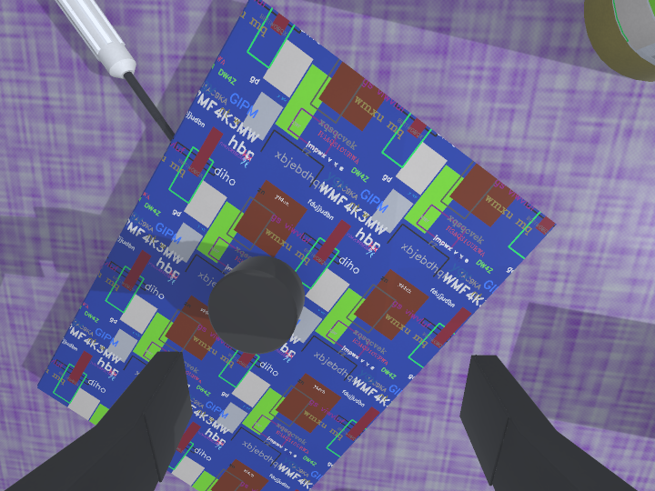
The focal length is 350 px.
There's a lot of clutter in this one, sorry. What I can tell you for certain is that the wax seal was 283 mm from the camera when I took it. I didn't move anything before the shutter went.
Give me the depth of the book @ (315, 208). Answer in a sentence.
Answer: Seen from the camera, the book @ (315, 208) lies at a depth of 143 mm.
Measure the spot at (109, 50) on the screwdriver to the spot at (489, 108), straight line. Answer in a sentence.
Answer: Taking depth into account, the spot at (109, 50) on the screwdriver and the spot at (489, 108) are 152 mm apart.
